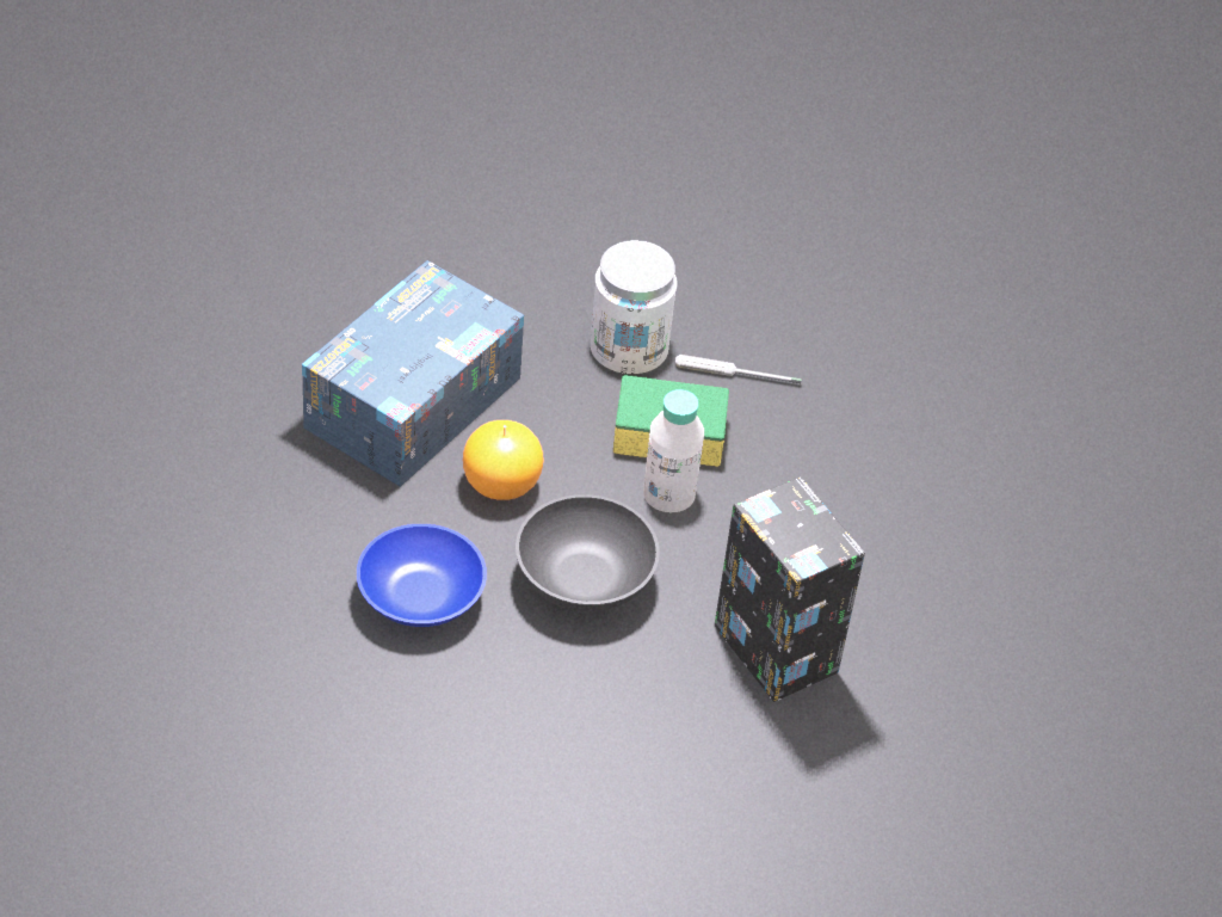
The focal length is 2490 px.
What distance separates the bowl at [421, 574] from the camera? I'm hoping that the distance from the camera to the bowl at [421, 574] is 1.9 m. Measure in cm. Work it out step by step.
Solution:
Physical size ~ 11.0 cm
Edge pixels: (357, 575), (486, 575)
Apparent size = 486 - 357 = 129 px
Depth = focal length * physical size / apparent size = 2490 * 11.0 / 129 = 212.3 cm
